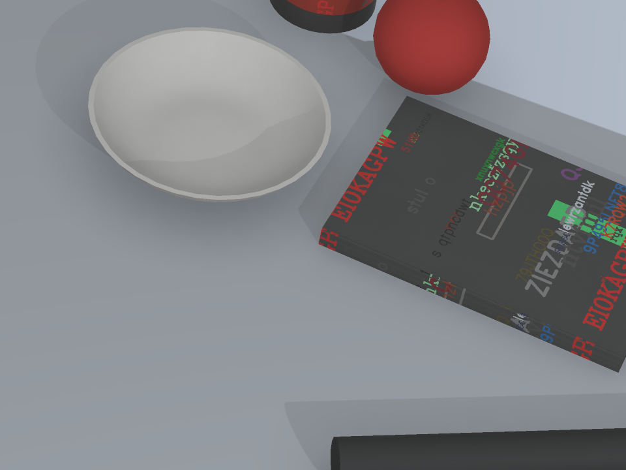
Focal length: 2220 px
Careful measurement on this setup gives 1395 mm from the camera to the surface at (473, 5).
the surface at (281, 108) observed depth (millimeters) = 1386
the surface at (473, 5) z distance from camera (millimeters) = 1395
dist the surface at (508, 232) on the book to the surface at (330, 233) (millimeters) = 109
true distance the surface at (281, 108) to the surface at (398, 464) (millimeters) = 286
